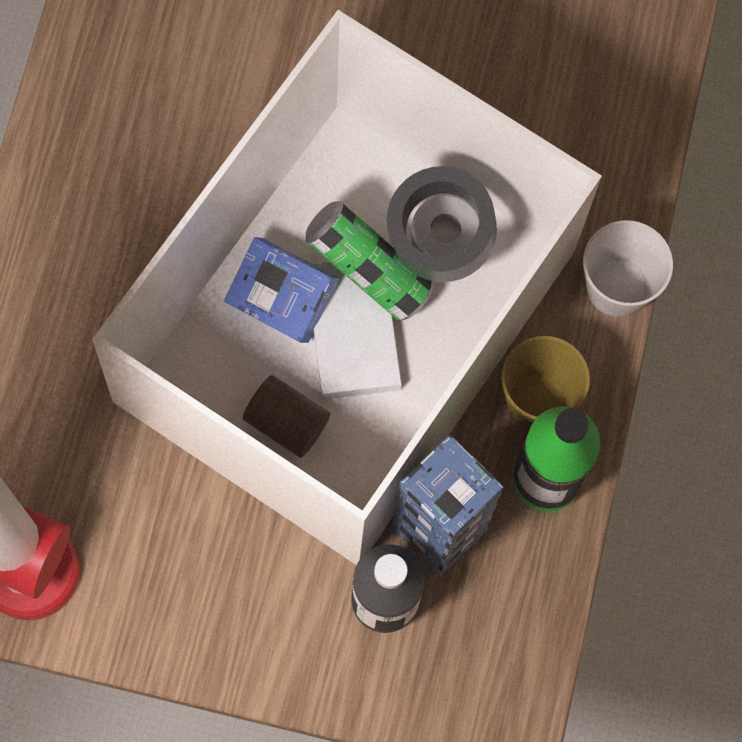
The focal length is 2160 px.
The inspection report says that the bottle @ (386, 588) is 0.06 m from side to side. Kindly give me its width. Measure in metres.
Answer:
0.06 m
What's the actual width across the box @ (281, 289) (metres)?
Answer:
approx. 0.09 m
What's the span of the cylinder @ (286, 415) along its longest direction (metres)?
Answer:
approx. 0.07 m
